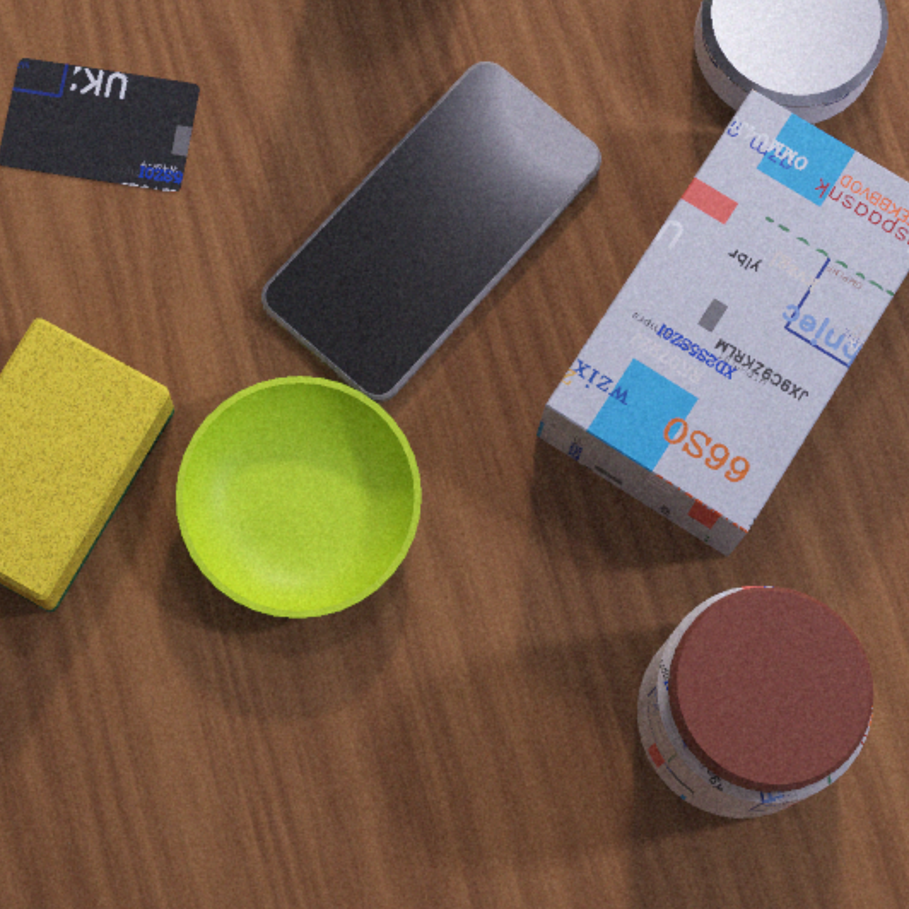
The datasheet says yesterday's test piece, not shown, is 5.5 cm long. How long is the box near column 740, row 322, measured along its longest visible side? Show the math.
Depth ≈ 106.8 cm
Edge pixels: (630, 494), (847, 147)
Apparent span = √((847 − 630)² + (494 − 147)²) = 409 px
Focal length ≈ 2470 px
True span = depth × apparent span ÷ focal length = 106.8 × 409 ÷ 2470 = 17.7 cm
